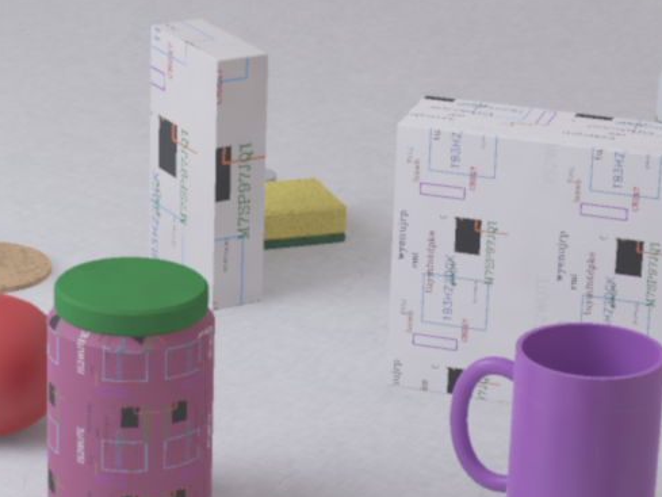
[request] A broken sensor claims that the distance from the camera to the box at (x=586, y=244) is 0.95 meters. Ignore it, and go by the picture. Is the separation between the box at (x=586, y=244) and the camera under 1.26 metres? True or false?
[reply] false
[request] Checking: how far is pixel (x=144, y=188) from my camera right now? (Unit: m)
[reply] Roughly 2.05 metres from the viewpoint.
